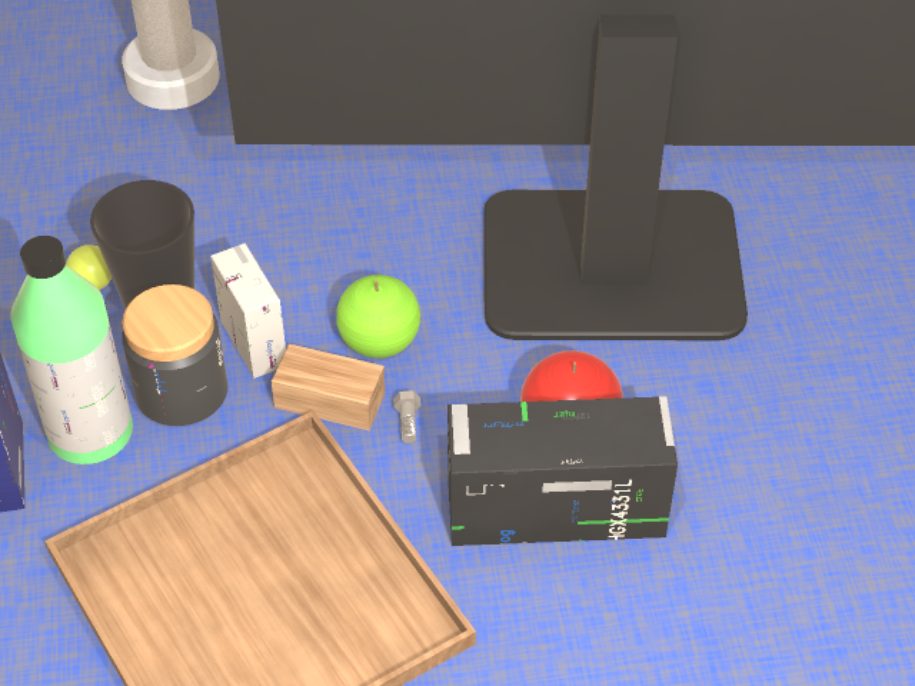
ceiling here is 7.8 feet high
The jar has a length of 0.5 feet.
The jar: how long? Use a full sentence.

The longest visible dimension of the jar is 0.5 feet.

